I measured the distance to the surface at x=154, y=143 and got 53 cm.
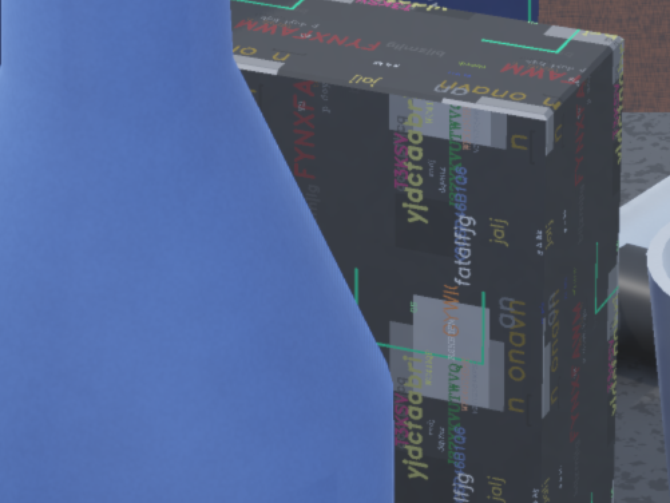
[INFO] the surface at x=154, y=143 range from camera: 53 cm
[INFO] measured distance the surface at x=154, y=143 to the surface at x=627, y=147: 47 cm
